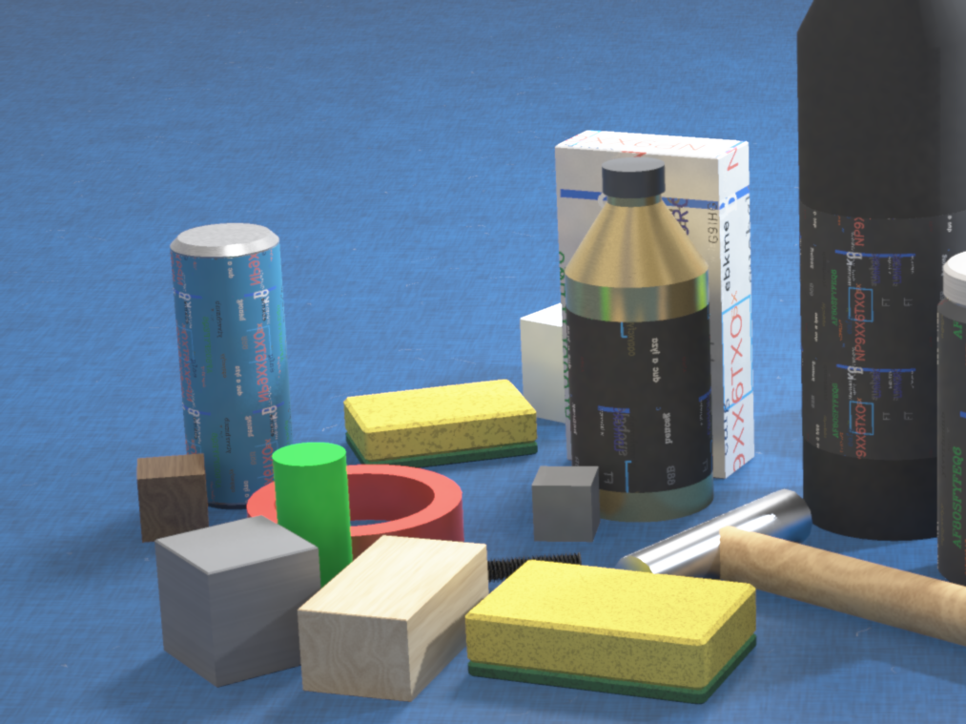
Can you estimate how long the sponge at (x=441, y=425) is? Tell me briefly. Along its longest axis, the sponge at (x=441, y=425) measures 0.1 m.
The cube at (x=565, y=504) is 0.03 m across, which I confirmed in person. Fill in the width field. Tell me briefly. The cube at (x=565, y=504) has a width of 0.03 m.
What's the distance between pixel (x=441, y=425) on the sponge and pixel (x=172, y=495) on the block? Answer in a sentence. A straight line from pixel (x=441, y=425) on the sponge to pixel (x=172, y=495) on the block would be 0.15 m long.
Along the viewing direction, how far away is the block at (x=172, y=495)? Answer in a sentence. Measured from the camera, the block at (x=172, y=495) is 1.38 m away.
